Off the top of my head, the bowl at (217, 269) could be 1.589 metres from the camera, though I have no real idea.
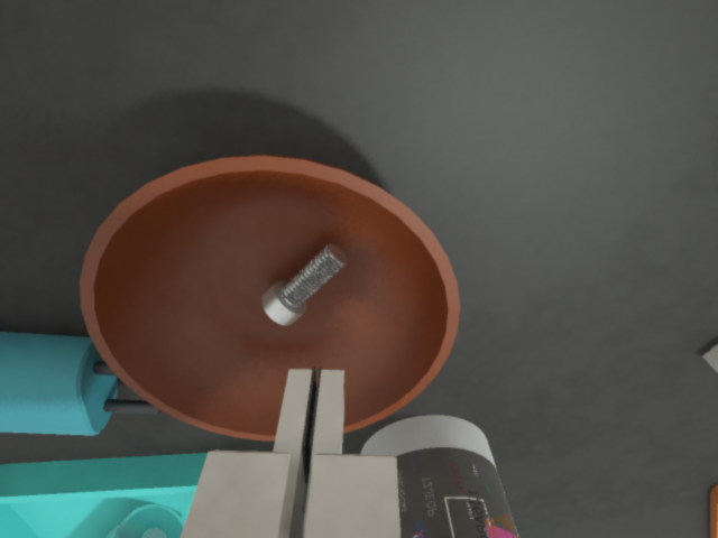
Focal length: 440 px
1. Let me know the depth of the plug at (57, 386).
The camera sees the plug at (57, 386) at a depth of 0.132 metres.
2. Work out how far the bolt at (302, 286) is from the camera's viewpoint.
The range from the camera to the bolt at (302, 286) is 0.126 metres.
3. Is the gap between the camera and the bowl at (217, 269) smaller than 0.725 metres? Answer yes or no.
yes
